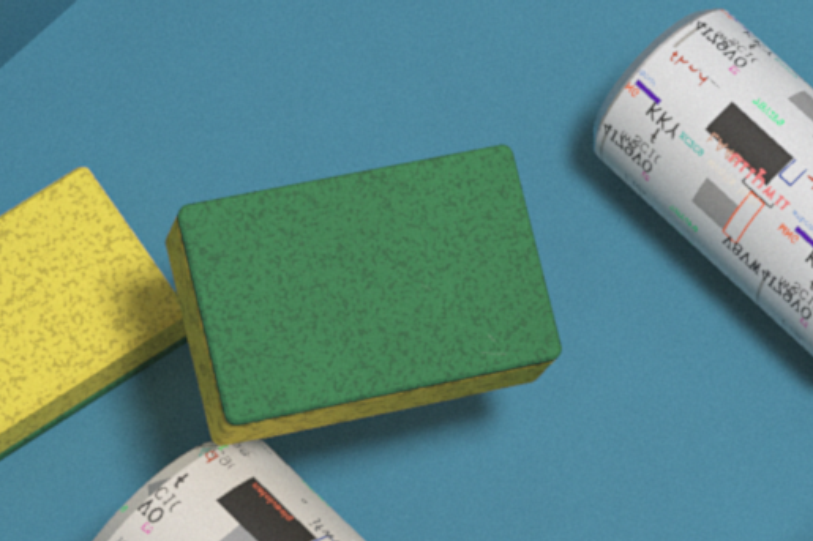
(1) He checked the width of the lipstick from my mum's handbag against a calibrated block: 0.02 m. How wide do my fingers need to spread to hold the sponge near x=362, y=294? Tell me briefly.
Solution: The span of the sponge near x=362, y=294 from edge to edge is 0.08 m.
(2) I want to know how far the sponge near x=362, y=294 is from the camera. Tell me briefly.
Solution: Measured from the camera, the sponge near x=362, y=294 is 1.29 m away.
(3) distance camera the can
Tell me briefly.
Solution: The can is at a depth of 1.35 m.
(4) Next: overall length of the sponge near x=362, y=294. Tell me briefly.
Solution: The true length of the sponge near x=362, y=294, not its pixel size, is 0.12 m.
